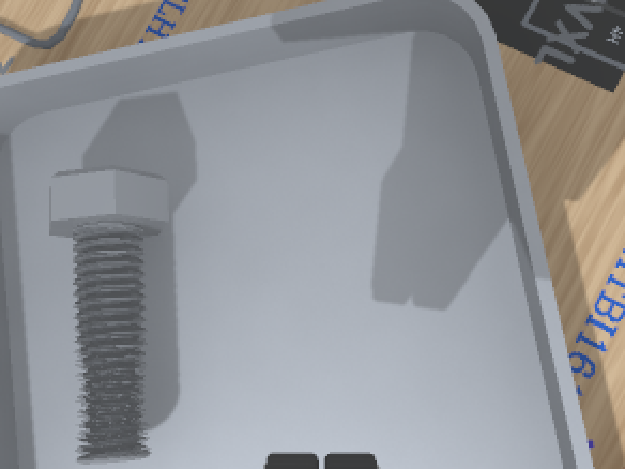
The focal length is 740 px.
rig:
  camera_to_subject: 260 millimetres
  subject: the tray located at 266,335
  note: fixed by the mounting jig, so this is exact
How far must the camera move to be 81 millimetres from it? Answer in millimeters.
That would be 179 millimetres.
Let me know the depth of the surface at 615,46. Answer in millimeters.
263 millimetres from the camera.
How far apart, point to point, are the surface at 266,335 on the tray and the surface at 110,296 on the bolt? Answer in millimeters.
I get 55 millimetres.
